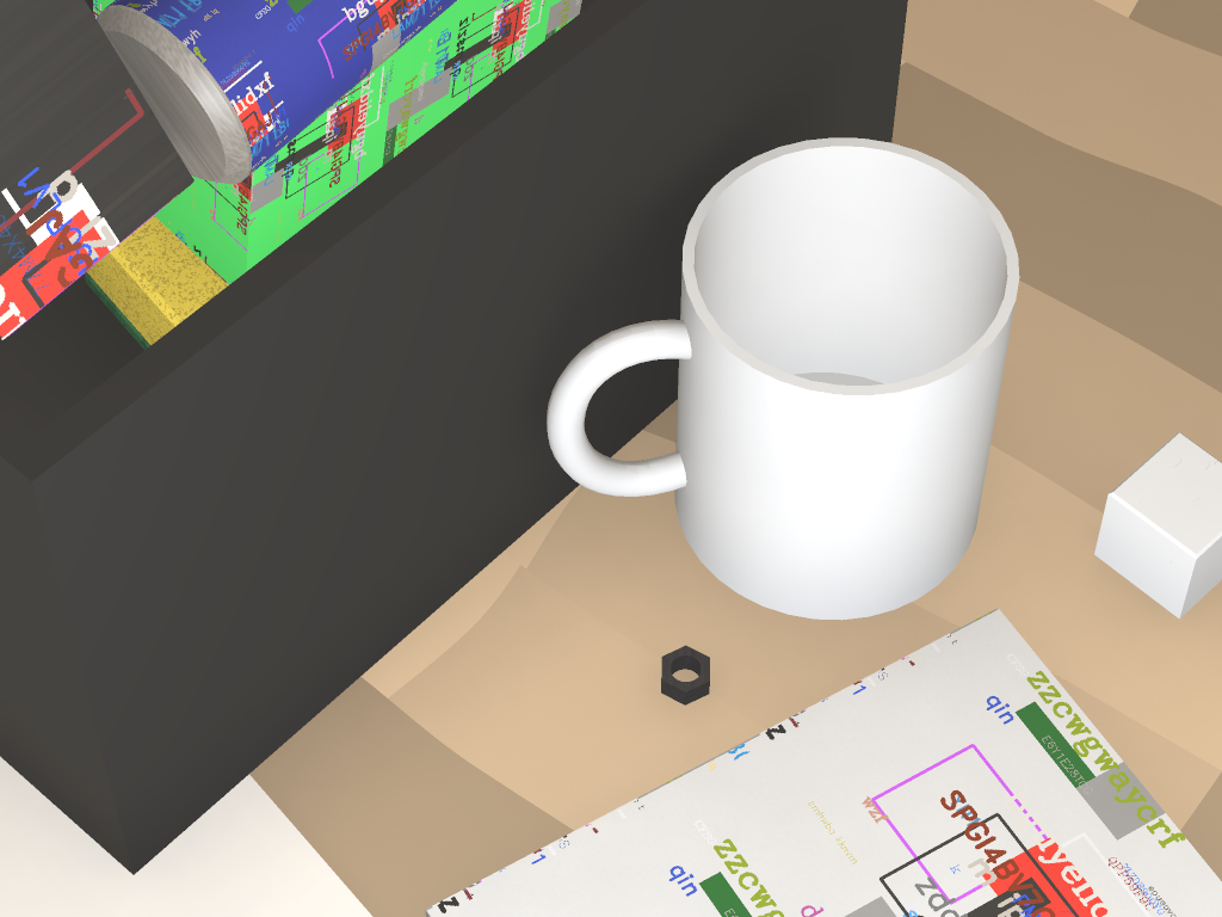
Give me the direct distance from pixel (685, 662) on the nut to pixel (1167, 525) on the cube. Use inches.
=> Approx. 5.2 inches
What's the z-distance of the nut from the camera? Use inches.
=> Approx. 31.6 inches
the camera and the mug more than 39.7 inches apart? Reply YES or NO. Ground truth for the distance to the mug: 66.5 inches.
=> YES
